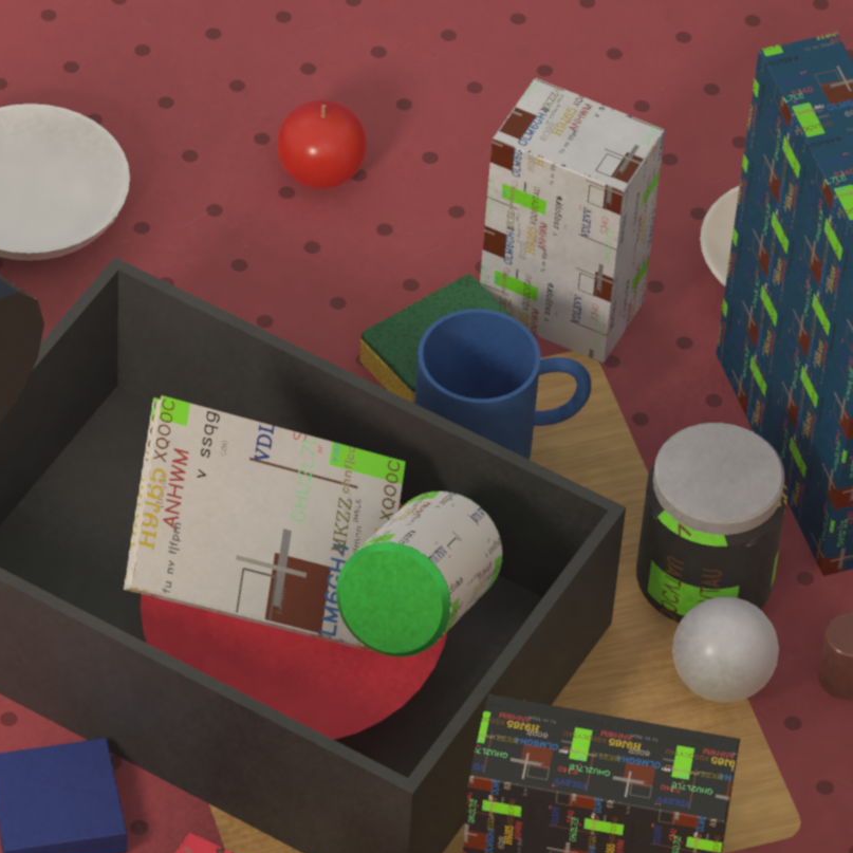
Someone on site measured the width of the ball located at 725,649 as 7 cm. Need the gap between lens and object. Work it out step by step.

Real size ≈ 7.0 cm (as stated)
Opposite edges: (672, 650), (778, 650)
Size in the image = 778 − 672 = 106 px
Focal length ≈ 5310 px
Depth = focal length × real size ÷ size in the image = 5310 × 7.0 ÷ 106 = 350.7 cm
